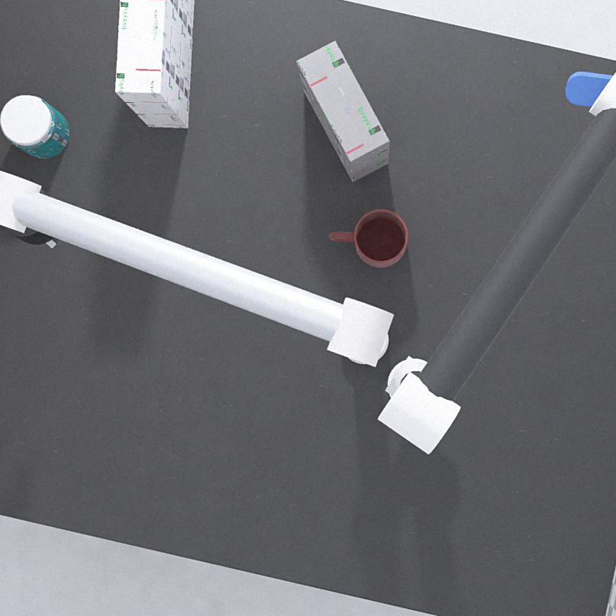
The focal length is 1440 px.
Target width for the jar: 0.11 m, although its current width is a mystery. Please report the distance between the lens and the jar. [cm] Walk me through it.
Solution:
True size ≈ 7.4 cm
Endpoints: (19, 148), (49, 104)
Size in the image = √((49 − 19)² + (148 − 104)²) = 53 px
Depth = focal length × true size ÷ size in the image = 1440 × 7.4 ÷ 53 = 201.1 cm
